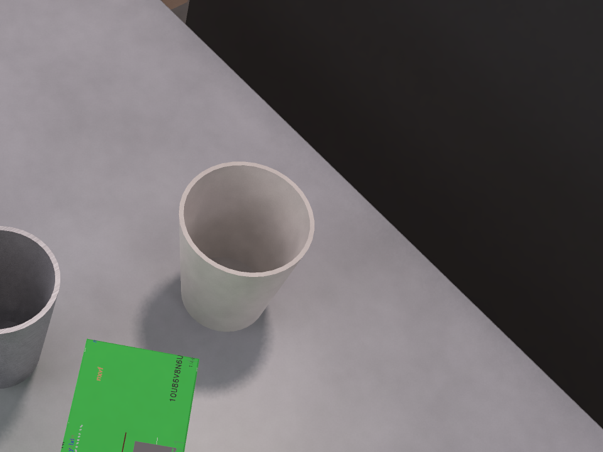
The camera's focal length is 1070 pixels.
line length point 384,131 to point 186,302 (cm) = 34.3
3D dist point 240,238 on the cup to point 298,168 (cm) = 10.6
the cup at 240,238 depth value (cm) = 77.1
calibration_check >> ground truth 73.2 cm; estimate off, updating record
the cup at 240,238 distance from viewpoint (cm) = 73.2
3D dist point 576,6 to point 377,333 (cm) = 26.5
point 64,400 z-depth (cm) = 67.2
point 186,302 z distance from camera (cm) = 71.5
